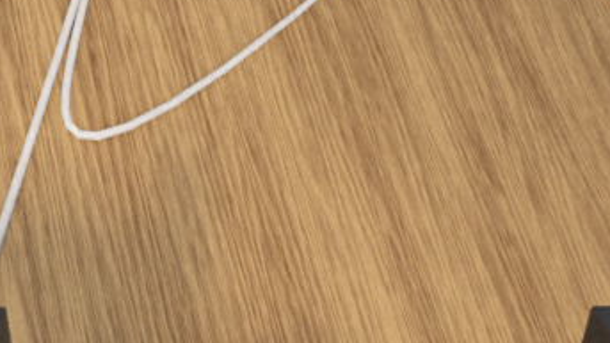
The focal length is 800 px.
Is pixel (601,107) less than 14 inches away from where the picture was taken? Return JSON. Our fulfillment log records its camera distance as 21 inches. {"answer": false}
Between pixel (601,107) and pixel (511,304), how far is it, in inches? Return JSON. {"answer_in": 7}
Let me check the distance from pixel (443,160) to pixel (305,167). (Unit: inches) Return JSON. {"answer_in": 3.5}
